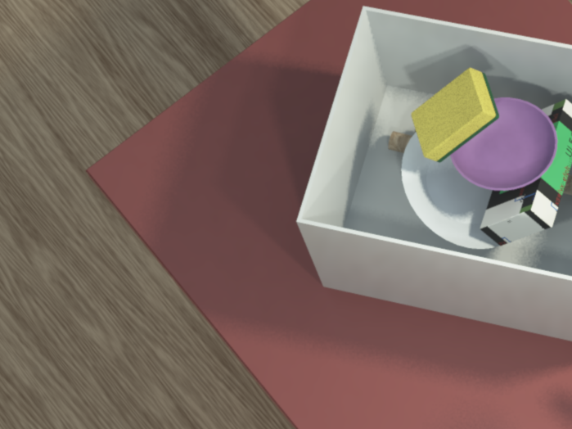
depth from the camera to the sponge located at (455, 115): 294 cm
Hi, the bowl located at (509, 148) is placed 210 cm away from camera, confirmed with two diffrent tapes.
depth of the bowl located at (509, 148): 210 cm
